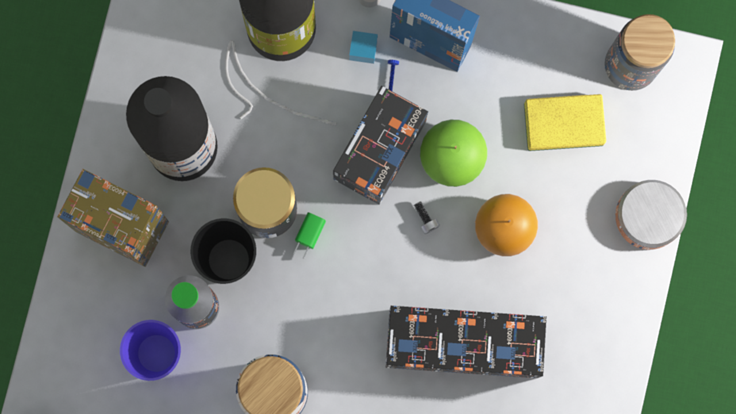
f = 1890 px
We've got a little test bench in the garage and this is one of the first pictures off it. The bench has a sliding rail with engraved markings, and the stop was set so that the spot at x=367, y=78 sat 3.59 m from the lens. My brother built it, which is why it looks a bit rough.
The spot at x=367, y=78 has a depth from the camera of 3.59 m.
